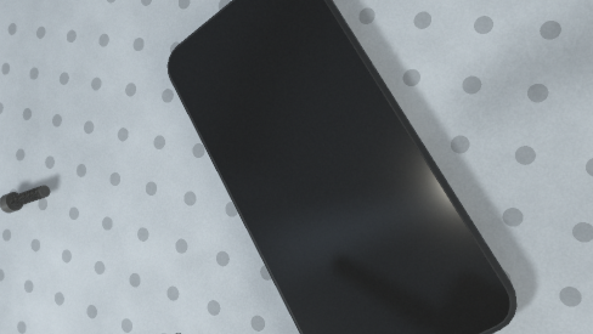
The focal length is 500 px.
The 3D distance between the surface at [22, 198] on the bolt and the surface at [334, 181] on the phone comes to 15.4 centimeters.
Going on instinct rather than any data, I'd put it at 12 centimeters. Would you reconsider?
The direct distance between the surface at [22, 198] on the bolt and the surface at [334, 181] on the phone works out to 15.4 centimeters.
